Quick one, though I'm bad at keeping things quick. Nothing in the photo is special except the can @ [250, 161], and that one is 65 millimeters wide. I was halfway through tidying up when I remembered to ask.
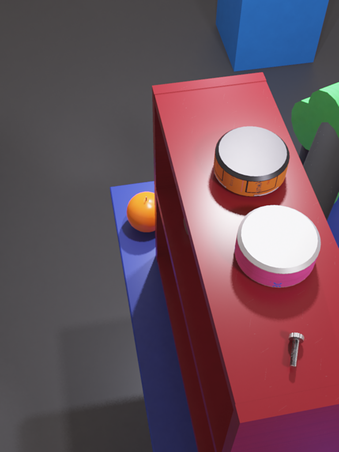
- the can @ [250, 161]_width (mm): 65
